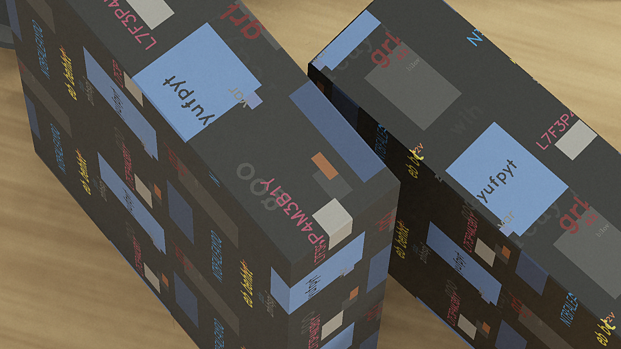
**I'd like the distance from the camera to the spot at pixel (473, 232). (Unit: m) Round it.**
1.3

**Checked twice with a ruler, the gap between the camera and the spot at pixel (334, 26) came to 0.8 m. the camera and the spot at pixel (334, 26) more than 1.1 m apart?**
Nope.

